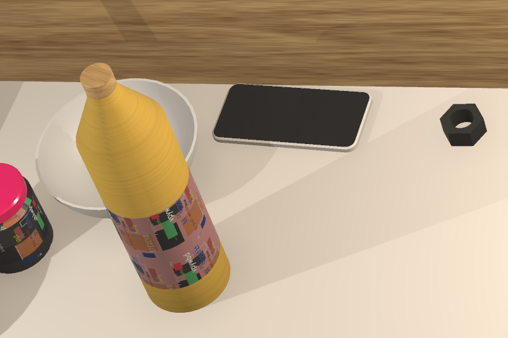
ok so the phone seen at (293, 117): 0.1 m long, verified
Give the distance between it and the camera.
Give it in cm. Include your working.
Actual size ≈ 10.0 cm (given)
Edge pixels: (220, 111), (365, 122)
Size in pixels = sqrt((365 - 220)^2 + (122 - 111)^2) = 145 px
Focal length ≈ 2230 px
Depth = focal length * actual size / size in pixels = 2230 * 10.0 / 145 = 153.8 cm
